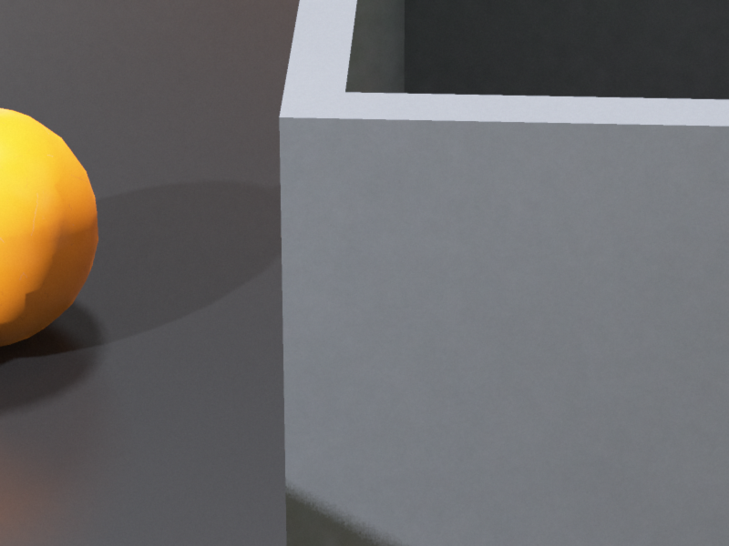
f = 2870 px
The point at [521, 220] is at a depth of 15.7 inches.
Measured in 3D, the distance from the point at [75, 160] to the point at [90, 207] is 0.5 inches.
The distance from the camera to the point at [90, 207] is 30.2 inches.
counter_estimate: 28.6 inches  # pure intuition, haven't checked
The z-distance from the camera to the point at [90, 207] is 30.2 inches.
